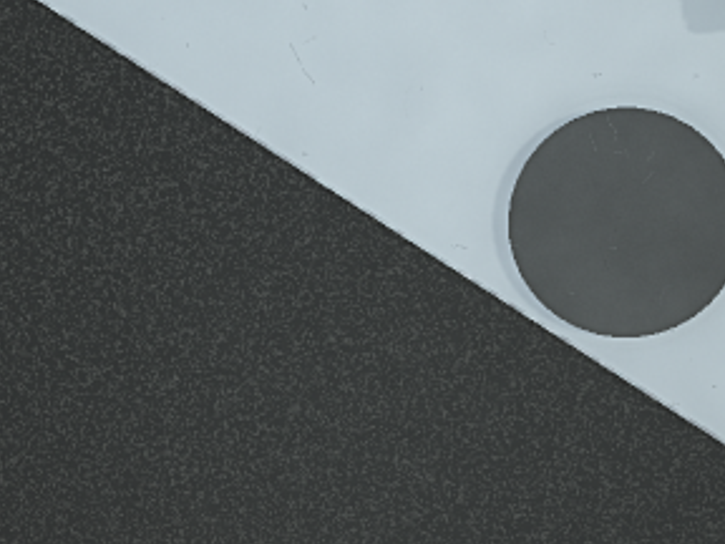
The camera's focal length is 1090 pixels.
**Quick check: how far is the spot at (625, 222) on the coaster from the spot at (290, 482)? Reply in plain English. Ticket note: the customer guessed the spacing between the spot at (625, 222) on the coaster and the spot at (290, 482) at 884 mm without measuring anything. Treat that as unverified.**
~1131 mm

